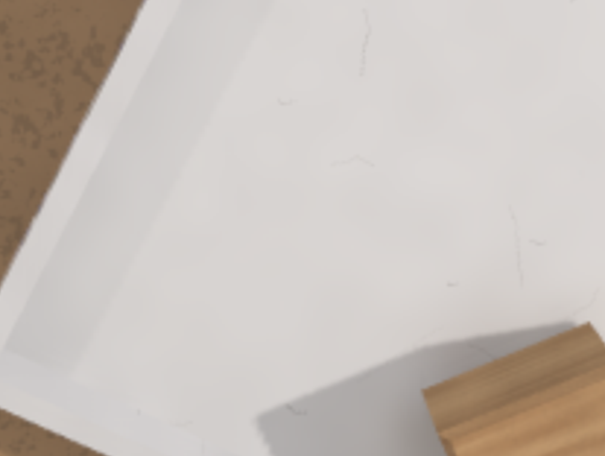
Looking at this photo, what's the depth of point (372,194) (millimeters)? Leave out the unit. 164
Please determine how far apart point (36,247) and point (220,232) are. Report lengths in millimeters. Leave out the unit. 25
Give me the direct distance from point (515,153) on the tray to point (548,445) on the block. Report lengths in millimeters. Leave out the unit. 38
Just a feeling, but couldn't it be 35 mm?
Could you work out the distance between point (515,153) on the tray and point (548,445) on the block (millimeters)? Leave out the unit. 38
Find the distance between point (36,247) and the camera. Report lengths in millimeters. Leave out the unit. 153
